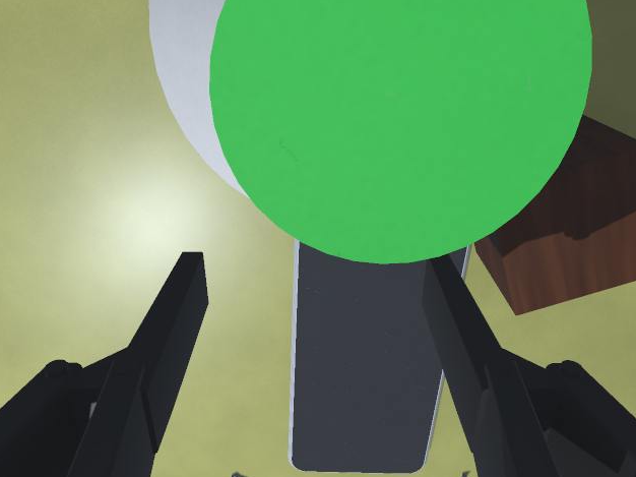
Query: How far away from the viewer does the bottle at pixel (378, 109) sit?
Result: 0.04 m
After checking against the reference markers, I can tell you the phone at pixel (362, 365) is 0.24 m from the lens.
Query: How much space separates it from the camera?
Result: 0.24 m
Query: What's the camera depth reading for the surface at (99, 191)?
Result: 0.209 m
